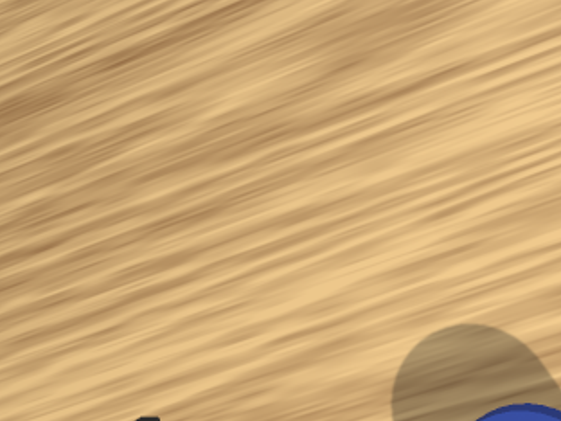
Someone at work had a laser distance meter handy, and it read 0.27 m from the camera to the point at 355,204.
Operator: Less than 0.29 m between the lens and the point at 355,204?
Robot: yes
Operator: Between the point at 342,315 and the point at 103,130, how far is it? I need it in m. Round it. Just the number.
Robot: 0.1
